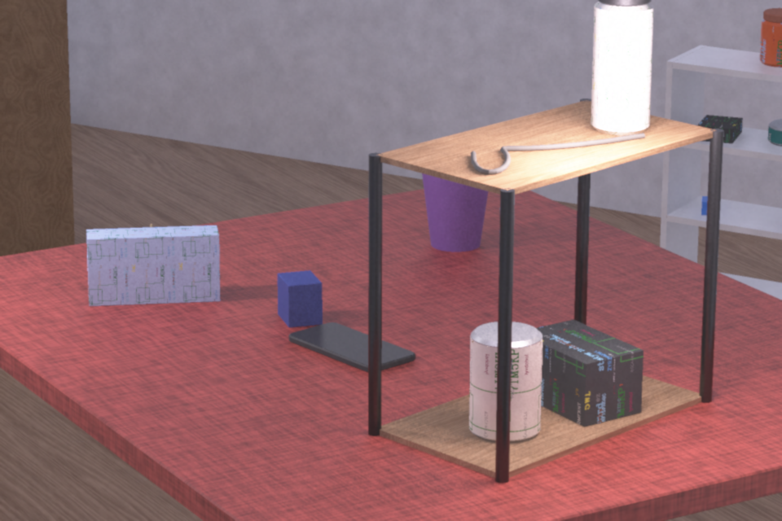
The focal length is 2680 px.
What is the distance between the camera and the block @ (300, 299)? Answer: 10.2ft
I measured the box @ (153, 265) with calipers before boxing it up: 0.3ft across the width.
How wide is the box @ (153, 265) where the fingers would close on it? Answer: 0.3ft
